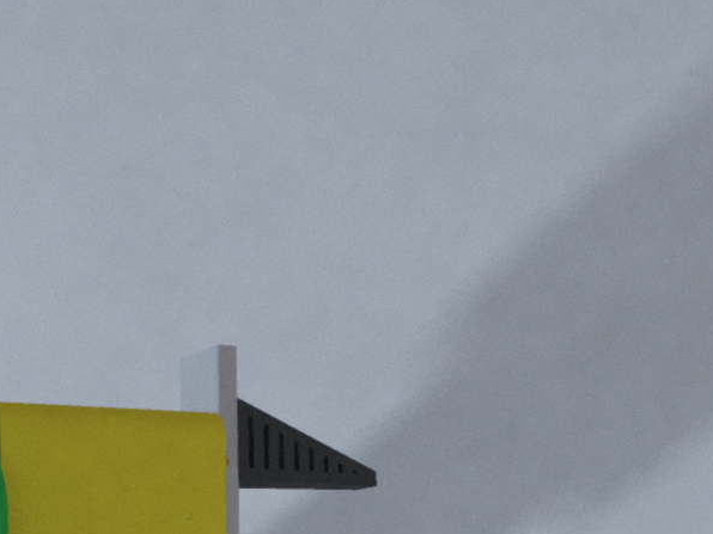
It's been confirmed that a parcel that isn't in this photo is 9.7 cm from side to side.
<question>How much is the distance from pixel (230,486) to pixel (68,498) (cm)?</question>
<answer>Around 4.6 centimeters.</answer>
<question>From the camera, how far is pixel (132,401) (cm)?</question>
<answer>Around 77.1 centimeters.</answer>
